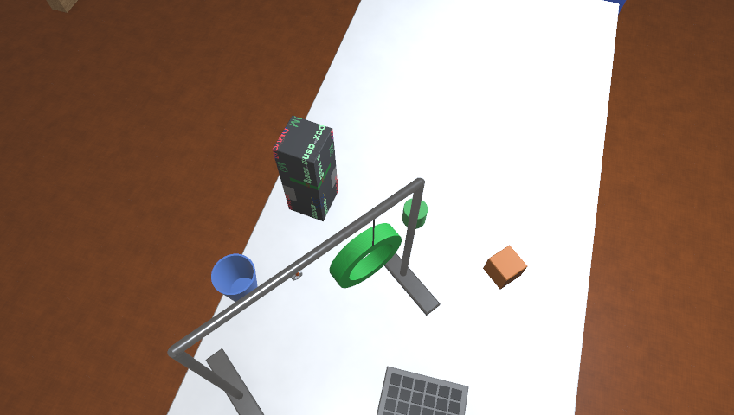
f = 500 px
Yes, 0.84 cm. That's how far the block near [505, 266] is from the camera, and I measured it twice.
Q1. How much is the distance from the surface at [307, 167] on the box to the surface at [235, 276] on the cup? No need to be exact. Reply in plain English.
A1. It's about 0.24 m.

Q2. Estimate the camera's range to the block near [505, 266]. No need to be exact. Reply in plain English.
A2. 0.84 cm can't be right. It looks like about 0.84 m.

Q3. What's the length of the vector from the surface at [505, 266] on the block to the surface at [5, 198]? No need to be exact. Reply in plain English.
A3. 1.88 m or so.

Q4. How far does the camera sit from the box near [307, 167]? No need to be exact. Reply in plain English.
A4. It's roughly 0.78 m from the lens.

